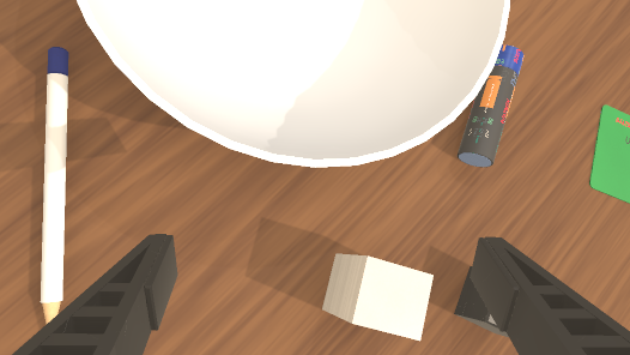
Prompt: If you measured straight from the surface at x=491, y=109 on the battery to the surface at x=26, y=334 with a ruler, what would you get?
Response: Roughly 236 mm.

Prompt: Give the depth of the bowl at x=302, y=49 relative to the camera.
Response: That's 225 mm.

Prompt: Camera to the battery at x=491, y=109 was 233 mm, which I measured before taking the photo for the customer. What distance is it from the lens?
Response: The camera is 233 mm from the battery at x=491, y=109.

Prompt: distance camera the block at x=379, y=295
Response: 180 mm from the camera.

